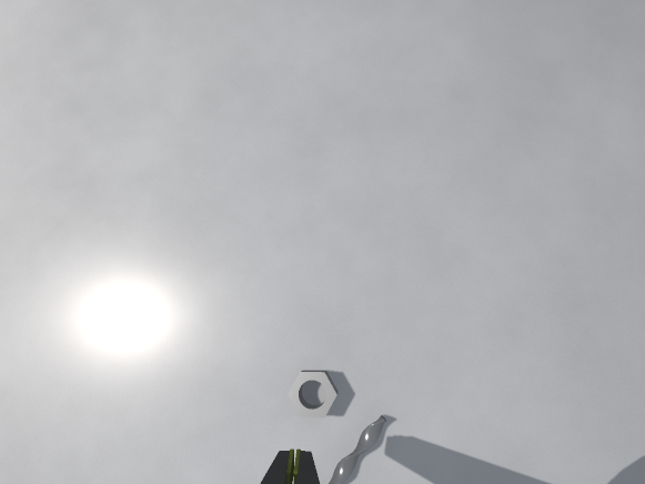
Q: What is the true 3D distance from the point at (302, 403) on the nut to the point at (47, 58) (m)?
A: approx. 0.252 metres
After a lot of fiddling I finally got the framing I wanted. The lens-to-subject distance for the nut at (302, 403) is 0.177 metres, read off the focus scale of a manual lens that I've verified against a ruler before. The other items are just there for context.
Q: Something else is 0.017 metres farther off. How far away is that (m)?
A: 0.194 metres
